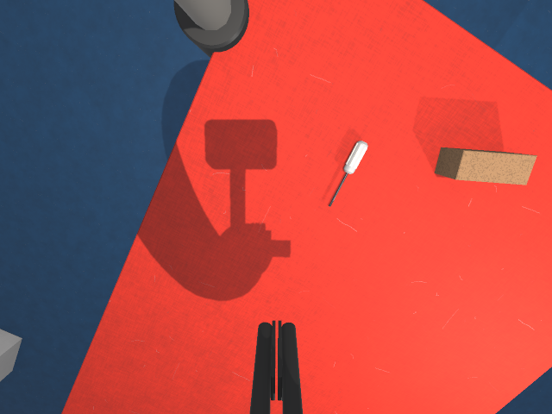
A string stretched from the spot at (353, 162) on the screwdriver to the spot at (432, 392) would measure 492 millimetres.
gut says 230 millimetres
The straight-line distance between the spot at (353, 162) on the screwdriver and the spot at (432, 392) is 492 millimetres.
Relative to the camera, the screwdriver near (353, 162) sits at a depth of 360 millimetres.
